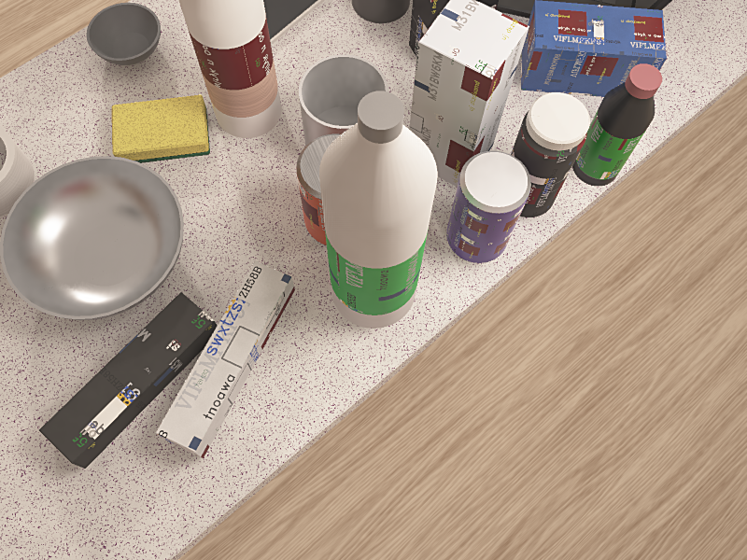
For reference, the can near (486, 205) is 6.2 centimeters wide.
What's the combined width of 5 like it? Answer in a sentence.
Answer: That comes to 31 centimeters.
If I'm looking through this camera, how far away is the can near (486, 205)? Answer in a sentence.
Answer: The depth is 65.1 centimeters.
